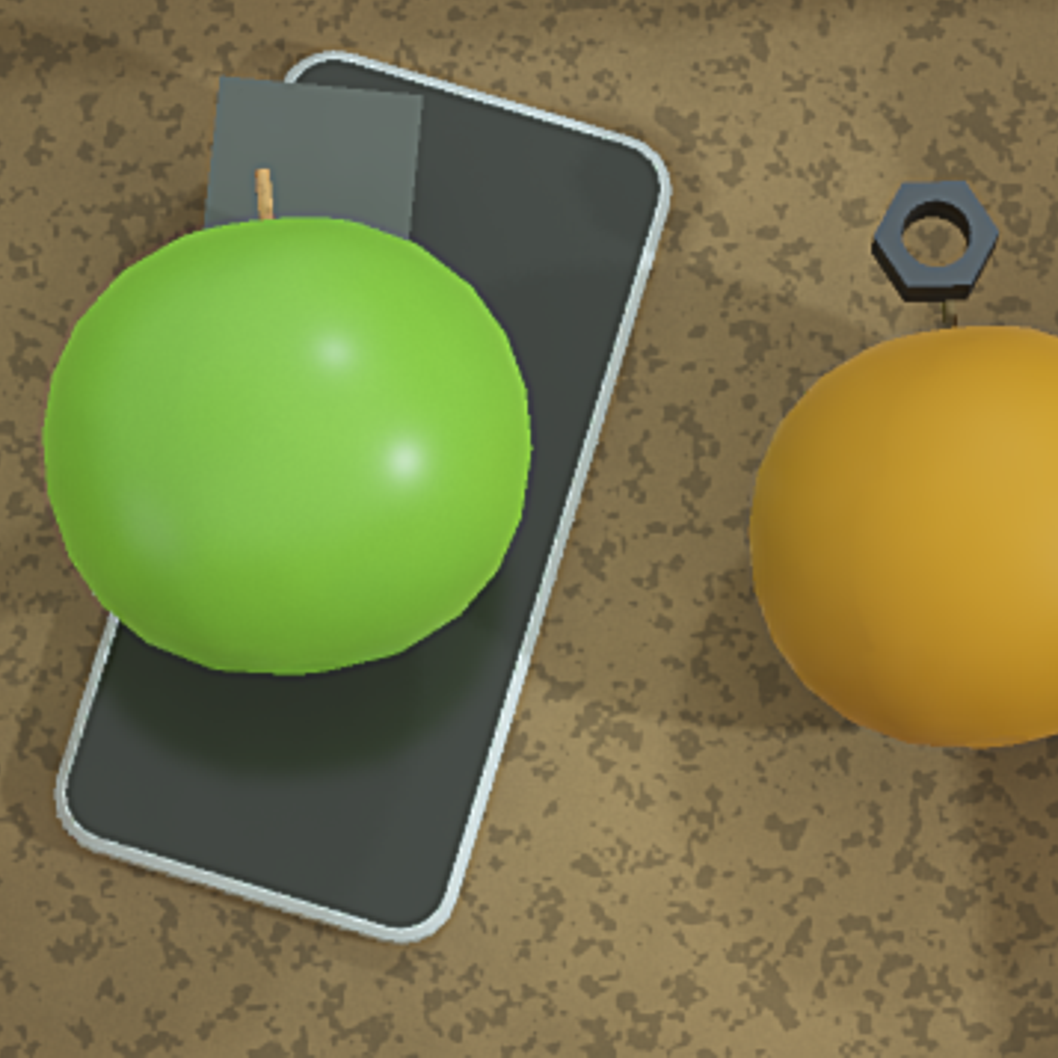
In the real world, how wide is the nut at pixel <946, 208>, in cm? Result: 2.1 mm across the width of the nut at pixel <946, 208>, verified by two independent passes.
It looks closer to 2.1 cm, so I'd double-check that 2.1 mm.
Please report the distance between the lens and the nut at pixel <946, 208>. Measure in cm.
I'd say 106.3 cm.
